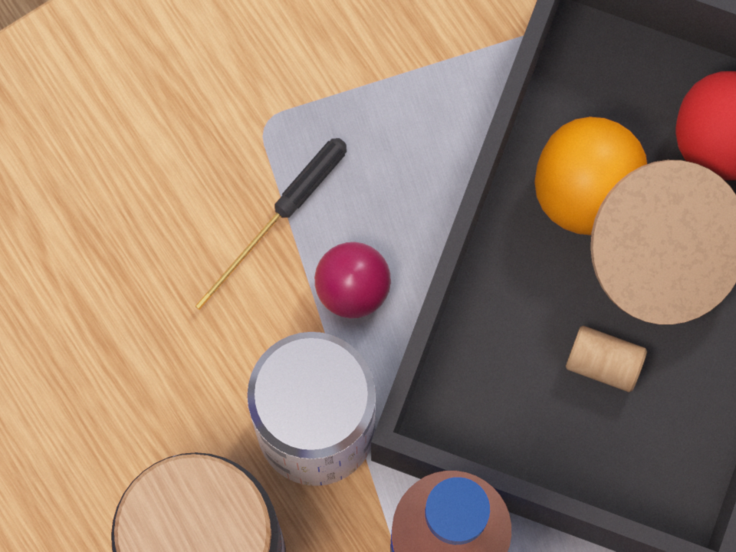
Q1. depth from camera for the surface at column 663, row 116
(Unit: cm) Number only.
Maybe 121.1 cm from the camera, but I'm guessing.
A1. 146.4

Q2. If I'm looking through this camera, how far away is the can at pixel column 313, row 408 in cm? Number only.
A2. 131

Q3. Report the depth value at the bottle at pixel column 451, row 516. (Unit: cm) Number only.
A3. 118.9

